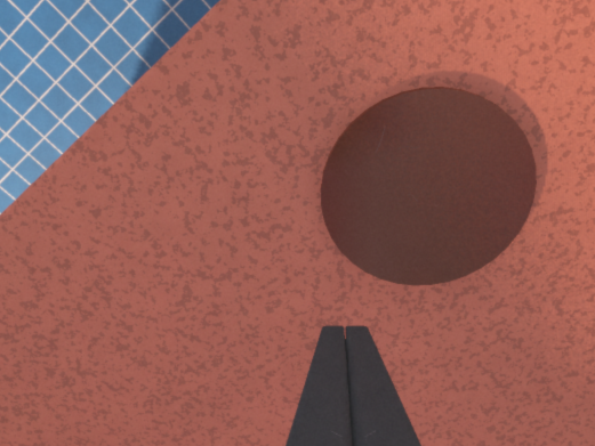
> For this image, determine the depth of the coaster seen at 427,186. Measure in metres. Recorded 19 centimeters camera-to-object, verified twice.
0.19 metres
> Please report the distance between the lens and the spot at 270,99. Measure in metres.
Around 0.18 metres
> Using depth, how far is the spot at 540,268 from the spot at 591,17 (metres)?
Around 0.099 metres
